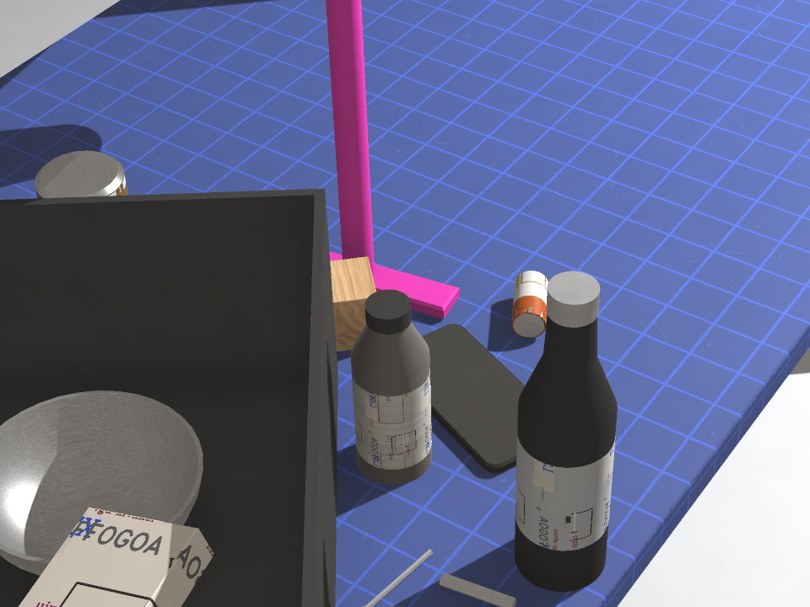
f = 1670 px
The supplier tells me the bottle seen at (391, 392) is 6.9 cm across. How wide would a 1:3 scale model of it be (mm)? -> 23 millimetres
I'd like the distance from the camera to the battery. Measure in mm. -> around 1696 millimetres
